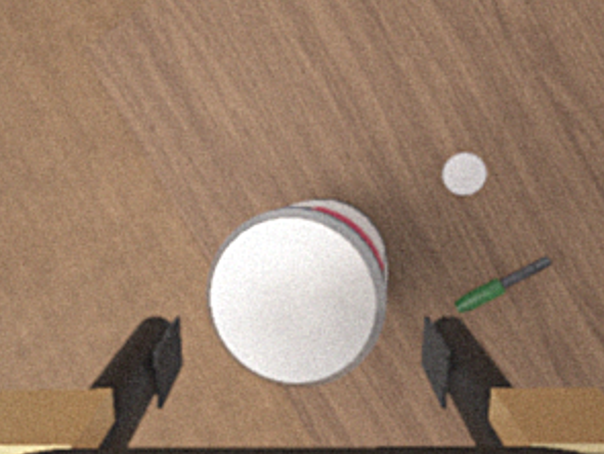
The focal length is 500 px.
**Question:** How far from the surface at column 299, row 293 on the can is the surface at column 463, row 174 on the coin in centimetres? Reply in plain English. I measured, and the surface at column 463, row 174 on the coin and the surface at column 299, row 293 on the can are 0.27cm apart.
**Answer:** That 0.27cm doesn't fit this picture. I'd estimate 14cm.

